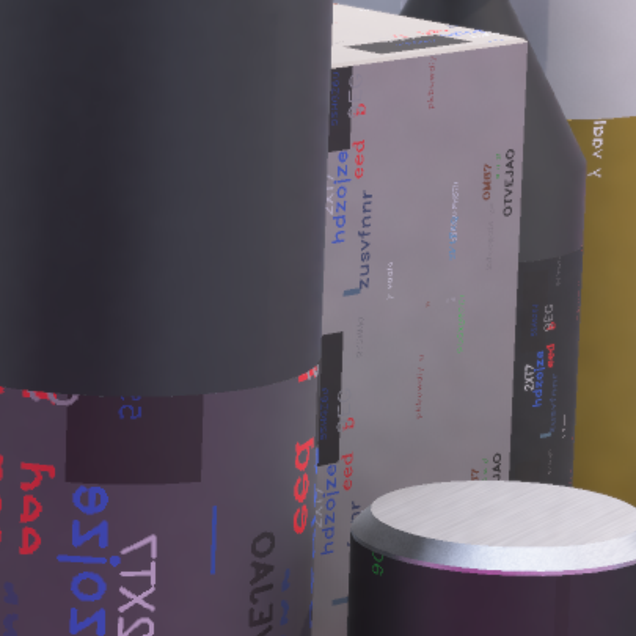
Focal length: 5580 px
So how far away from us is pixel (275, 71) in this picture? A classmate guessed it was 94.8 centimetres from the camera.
Around 113.2 centimetres
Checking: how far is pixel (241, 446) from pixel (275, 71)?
Around 7.8 centimetres
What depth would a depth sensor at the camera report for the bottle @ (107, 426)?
Around 113.3 centimetres
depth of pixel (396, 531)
Around 116.6 centimetres
